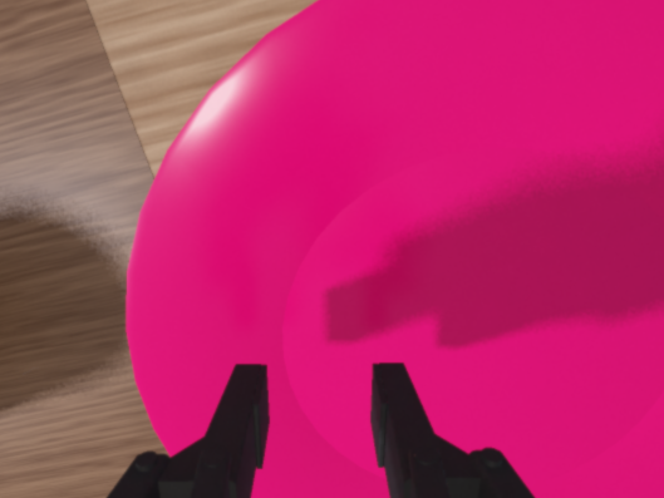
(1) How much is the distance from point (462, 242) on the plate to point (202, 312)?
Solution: 9.7 cm.
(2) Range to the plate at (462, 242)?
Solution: 15.4 cm.
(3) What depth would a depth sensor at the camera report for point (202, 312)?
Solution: 15.9 cm.
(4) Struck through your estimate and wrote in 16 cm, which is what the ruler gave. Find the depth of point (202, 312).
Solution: 16 cm.
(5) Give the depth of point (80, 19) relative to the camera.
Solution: 13.8 cm.
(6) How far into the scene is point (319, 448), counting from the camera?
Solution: 18.8 cm.
